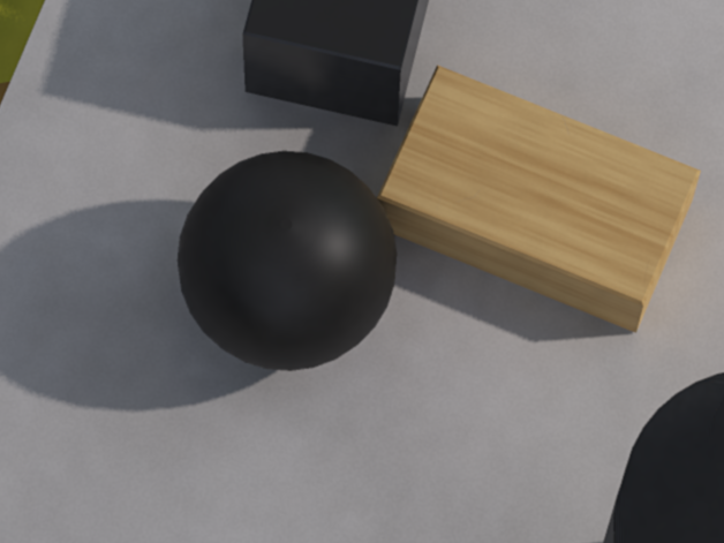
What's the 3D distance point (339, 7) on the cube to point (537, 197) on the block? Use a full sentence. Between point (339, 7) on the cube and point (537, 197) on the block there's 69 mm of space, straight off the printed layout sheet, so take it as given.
Taking depth into account, point (339, 7) on the cube and point (537, 197) on the block are 69 mm apart.
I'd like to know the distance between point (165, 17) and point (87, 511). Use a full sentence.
In the real scene, point (165, 17) and point (87, 511) are separated by 135 mm, point to point.
